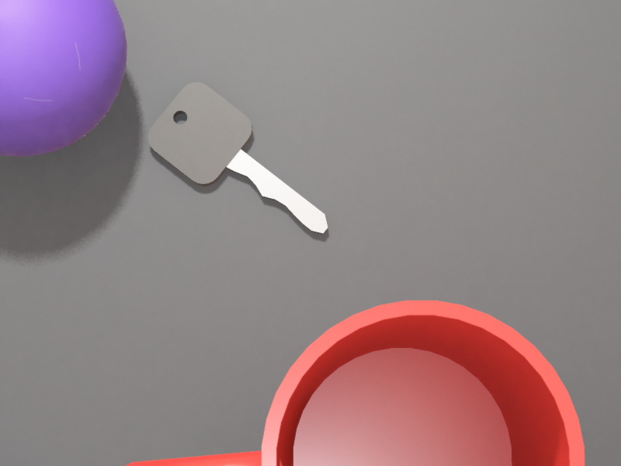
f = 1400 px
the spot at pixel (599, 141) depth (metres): 0.395
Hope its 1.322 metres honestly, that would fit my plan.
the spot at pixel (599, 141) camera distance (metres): 0.395
